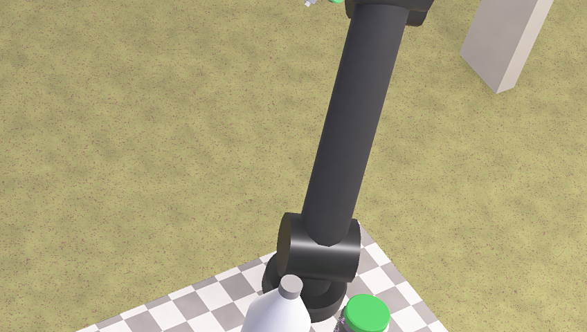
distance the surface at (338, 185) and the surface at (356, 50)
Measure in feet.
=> 0.7
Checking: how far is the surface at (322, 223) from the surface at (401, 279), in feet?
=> 0.9
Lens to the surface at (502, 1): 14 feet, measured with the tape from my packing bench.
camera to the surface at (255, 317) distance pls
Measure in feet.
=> 7.5
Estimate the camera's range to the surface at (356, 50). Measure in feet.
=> 7.7
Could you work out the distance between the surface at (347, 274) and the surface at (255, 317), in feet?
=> 1
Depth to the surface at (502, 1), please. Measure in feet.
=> 14
